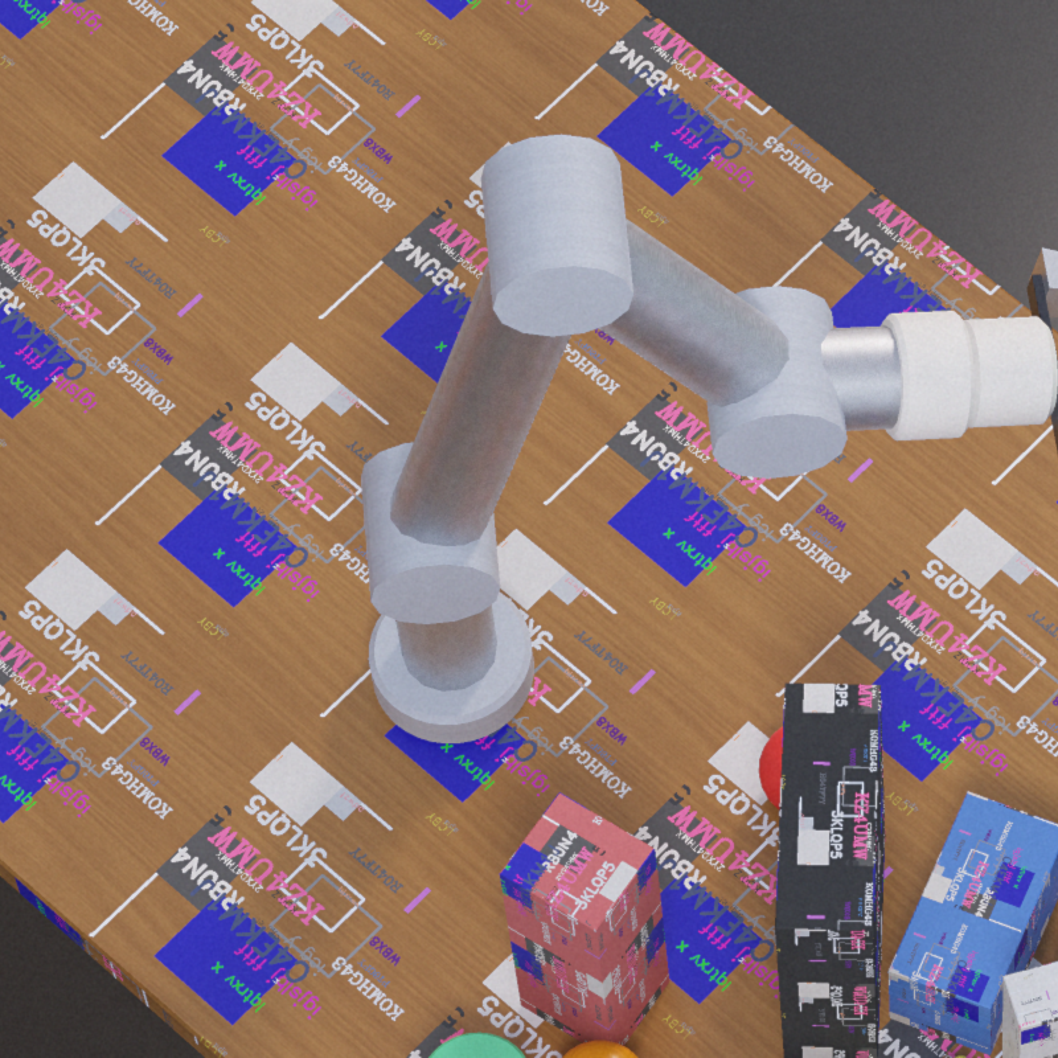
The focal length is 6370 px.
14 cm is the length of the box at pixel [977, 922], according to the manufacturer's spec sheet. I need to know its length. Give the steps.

Actual span = 14.0 cm, as given
No estimate is needed, so the answer is 14.0 cm.
